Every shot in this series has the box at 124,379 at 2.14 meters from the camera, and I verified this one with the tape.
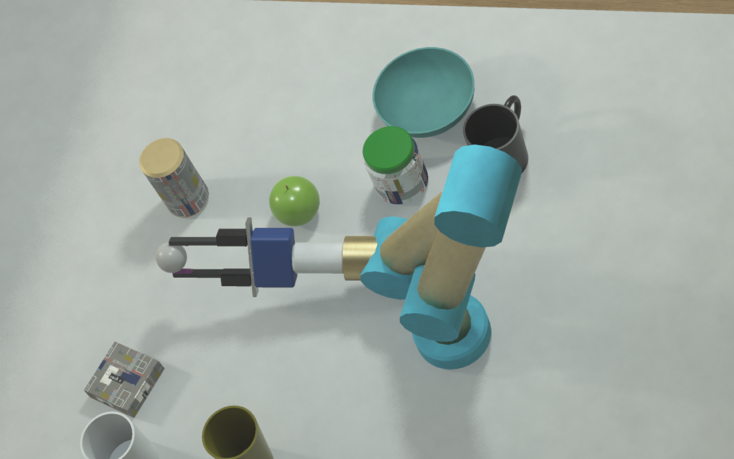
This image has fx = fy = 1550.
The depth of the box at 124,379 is 2.14 meters.
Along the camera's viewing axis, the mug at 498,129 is 2.2 meters out.
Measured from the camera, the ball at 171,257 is 2.11 meters away.
